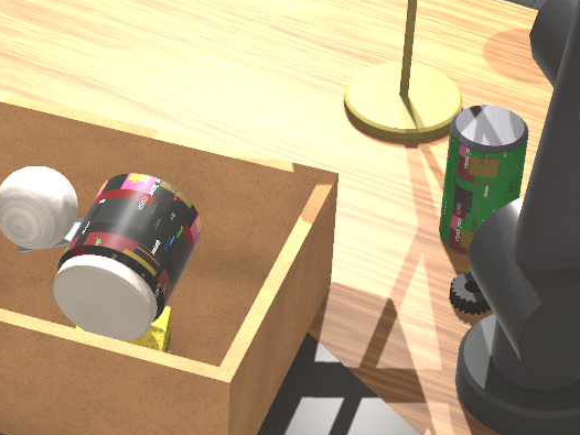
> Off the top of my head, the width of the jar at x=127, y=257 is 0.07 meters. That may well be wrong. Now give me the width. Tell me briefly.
roughly 0.09 meters
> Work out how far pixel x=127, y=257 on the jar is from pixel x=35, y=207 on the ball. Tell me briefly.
Somewhere around 0.12 meters.
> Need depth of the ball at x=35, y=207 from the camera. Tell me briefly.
Roughly 1.57 meters from the viewpoint.
